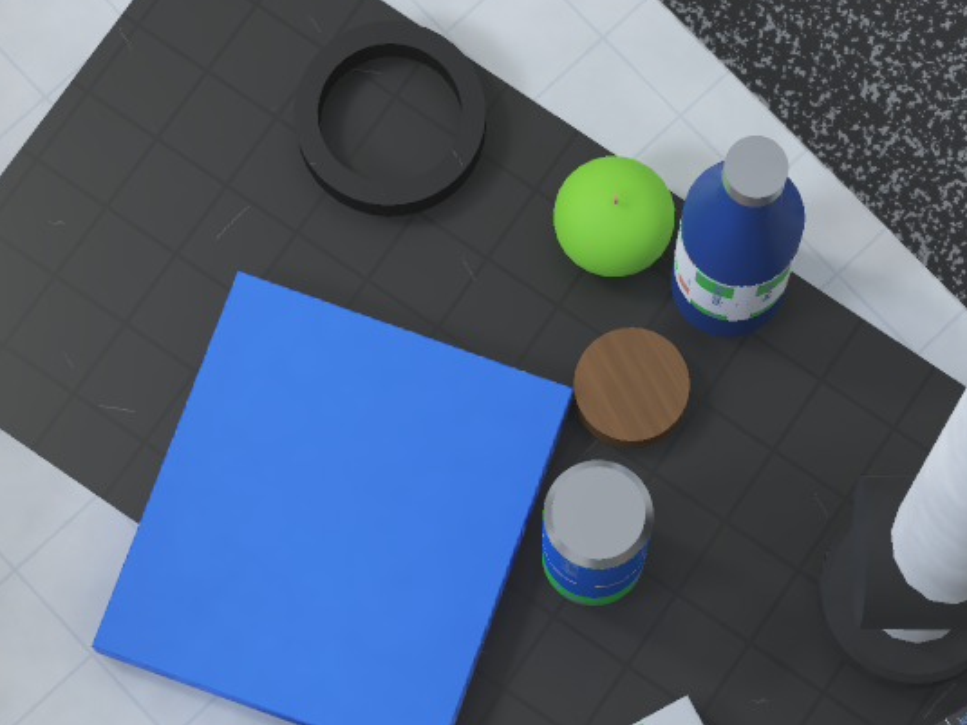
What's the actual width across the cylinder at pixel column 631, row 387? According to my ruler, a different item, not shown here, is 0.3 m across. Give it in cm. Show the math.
Distance from the camera ≈ 178.0 cm
Edge pixels: (573, 387), (687, 387)
Apparent size = 687 − 573 = 114 px
Focal length ≈ 3440 px
Actual size = distance from the camera × apparent size ÷ focal length = 178.0 × 114 ÷ 3440 = 5.9 cm
